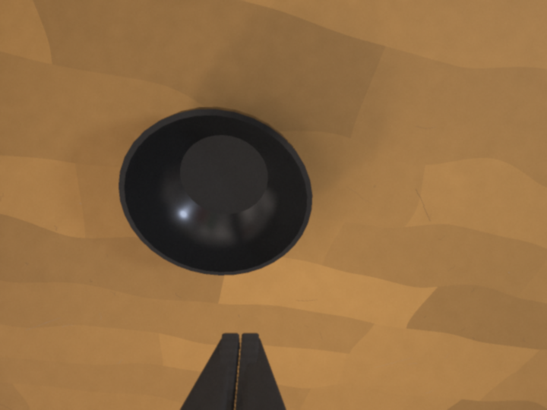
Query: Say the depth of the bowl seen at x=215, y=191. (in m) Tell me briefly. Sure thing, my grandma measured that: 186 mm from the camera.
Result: That's given as 0.186 metres.
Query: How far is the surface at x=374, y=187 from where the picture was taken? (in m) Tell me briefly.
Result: The camera is 0.192 metres from the surface at x=374, y=187.
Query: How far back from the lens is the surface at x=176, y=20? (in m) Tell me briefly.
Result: The camera is 0.143 metres from the surface at x=176, y=20.
